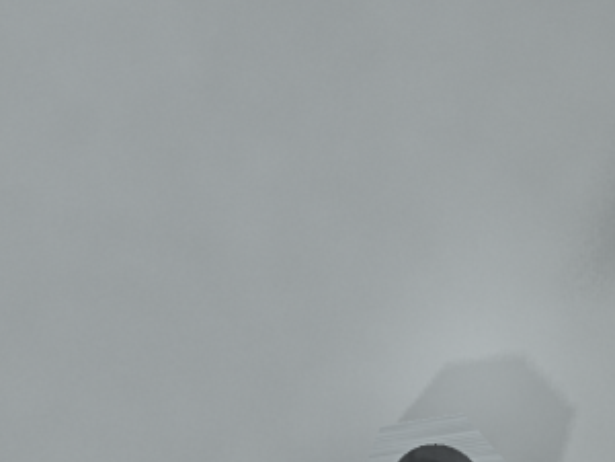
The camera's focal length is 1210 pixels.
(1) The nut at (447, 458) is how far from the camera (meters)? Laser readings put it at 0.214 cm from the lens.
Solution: About 0.214 meters, going by the photo. Is 0.214 cm a typo?
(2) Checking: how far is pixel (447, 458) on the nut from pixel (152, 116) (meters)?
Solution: Just about 0.095 meters.
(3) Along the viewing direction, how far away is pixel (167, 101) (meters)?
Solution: Approximately 0.257 meters.
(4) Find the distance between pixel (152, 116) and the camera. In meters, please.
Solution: I'd say 0.255 meters.
